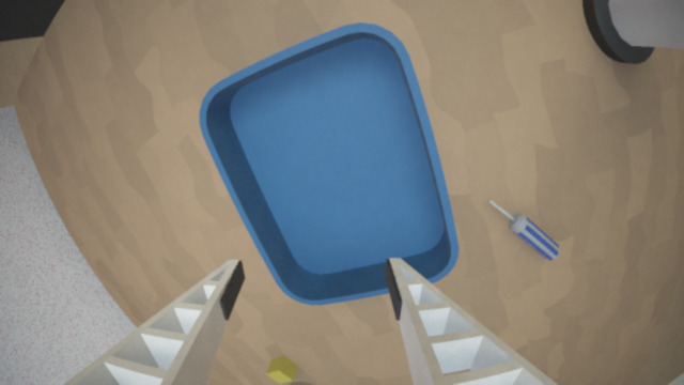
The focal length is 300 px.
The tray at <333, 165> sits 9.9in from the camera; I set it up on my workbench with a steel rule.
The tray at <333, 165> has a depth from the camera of 9.9in.
